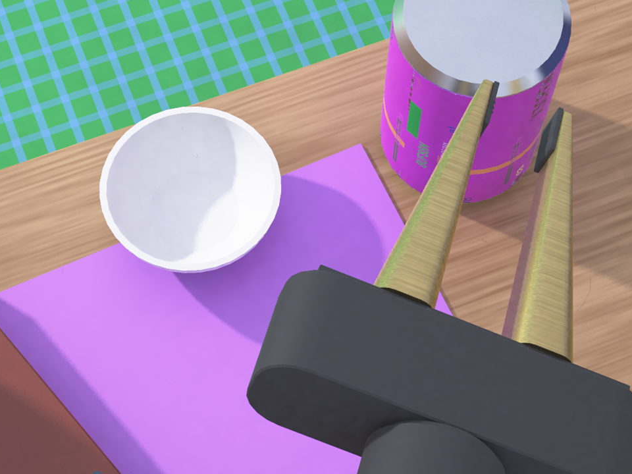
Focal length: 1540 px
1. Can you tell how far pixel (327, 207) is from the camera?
0.716m
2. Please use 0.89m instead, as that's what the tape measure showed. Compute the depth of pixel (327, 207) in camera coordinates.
0.89m
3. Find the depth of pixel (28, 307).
0.863m
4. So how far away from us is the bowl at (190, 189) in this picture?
0.888m
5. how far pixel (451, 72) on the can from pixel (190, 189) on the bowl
0.19m
